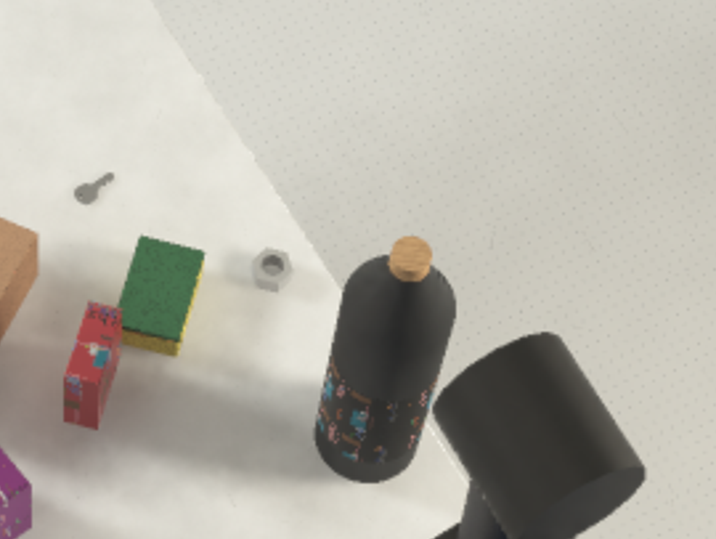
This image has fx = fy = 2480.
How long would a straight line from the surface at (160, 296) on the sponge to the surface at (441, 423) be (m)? ~0.54 meters
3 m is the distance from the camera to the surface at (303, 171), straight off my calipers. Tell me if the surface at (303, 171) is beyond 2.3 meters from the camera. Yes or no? yes
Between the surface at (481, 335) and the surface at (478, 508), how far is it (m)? ~1.29 meters
